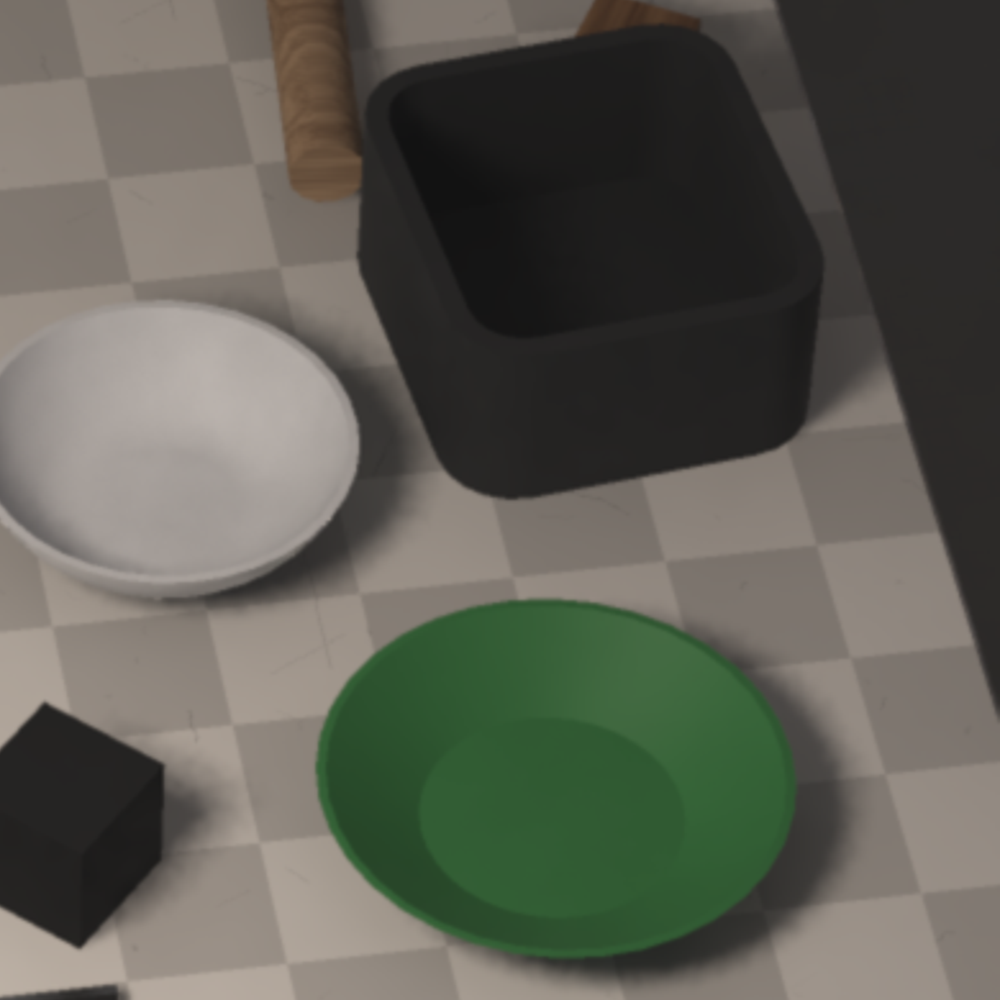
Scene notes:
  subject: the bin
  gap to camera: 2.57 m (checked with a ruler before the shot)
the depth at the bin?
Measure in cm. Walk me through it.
Distance ≈ 257.0 cm (given)
Answer: 257.0 cm
